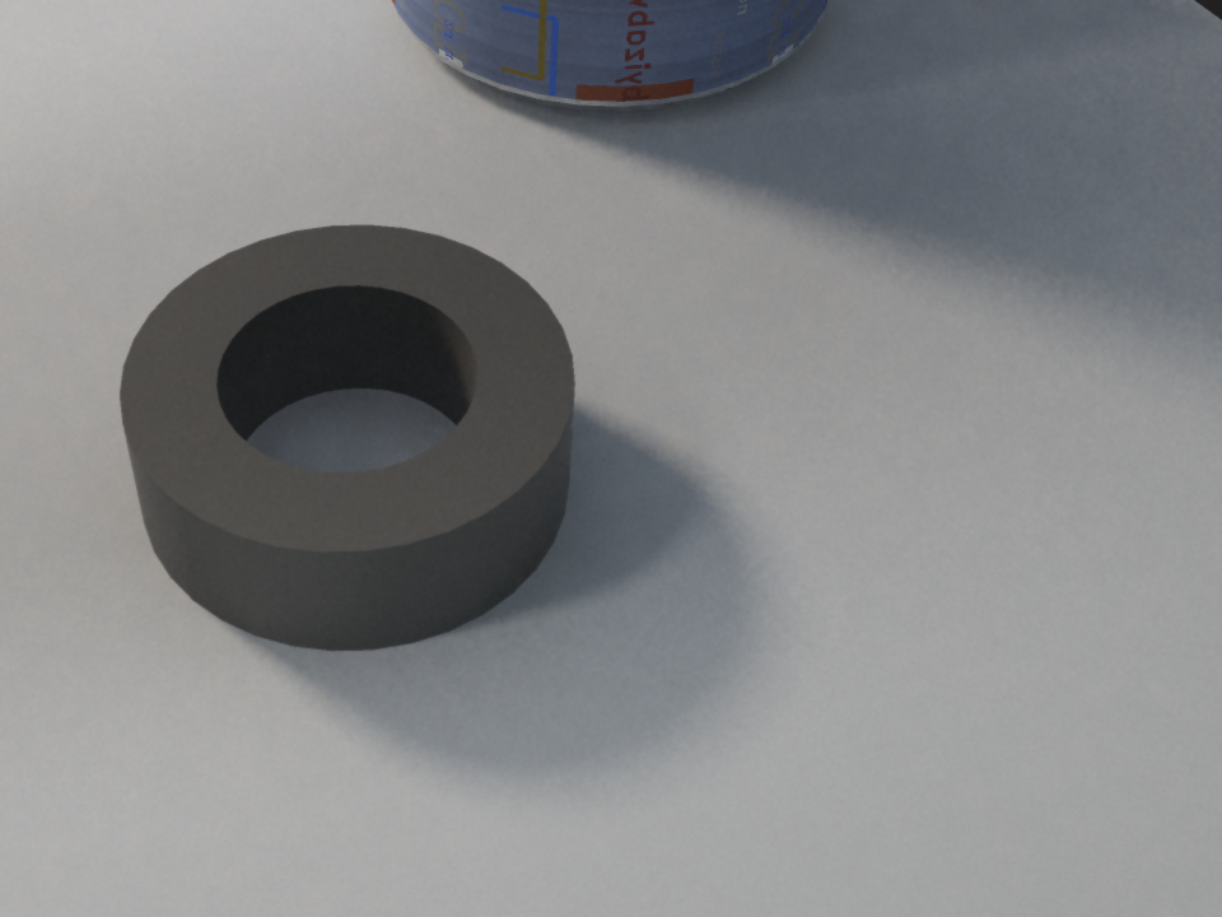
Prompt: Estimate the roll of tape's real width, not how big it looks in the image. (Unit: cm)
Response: Somewhere near 5.3 cm.

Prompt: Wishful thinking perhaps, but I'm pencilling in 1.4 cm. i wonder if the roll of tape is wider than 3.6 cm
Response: yes

